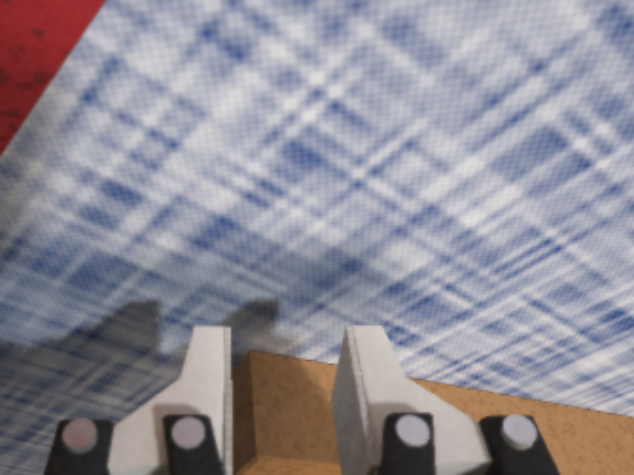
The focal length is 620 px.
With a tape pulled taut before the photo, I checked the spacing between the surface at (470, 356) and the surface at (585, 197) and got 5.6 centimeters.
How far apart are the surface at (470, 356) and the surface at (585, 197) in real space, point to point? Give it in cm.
5.6 centimeters
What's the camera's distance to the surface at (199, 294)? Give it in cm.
12.7 centimeters
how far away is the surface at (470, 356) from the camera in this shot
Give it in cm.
16 centimeters
